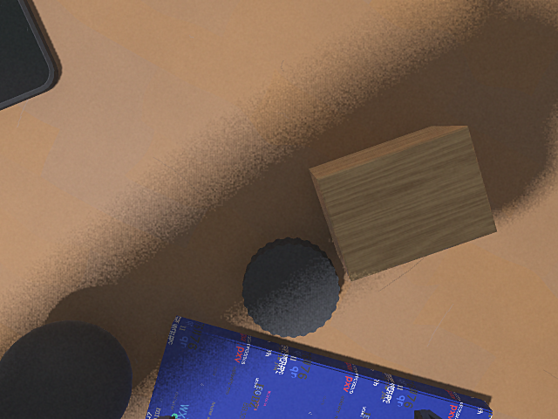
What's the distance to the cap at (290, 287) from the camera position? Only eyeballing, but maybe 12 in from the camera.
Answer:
I'd estimate 10.6 in.
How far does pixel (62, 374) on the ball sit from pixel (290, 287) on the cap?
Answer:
approx 4.6 in
